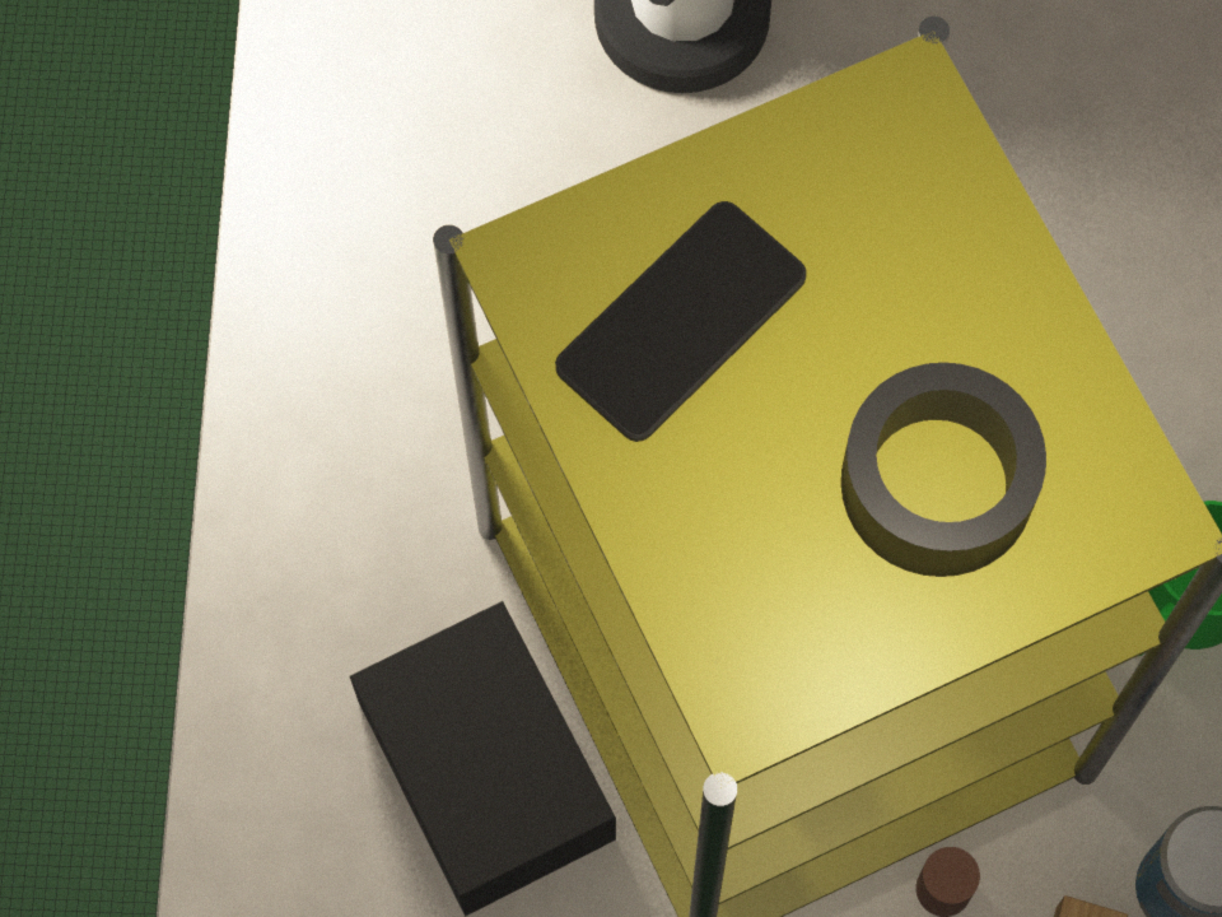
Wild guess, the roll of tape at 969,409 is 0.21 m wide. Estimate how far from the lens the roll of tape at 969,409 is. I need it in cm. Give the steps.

Physical size ≈ 10.6 cm
Endpoints: (847, 445), (1039, 493)
Apparent size = √((1039 − 847)² + (493 − 445)²) = 198 px
Focal length ≈ 2880 px
Depth = focal length × physical size / apparent size = 2880 × 10.6 / 198 = 154.2 cm
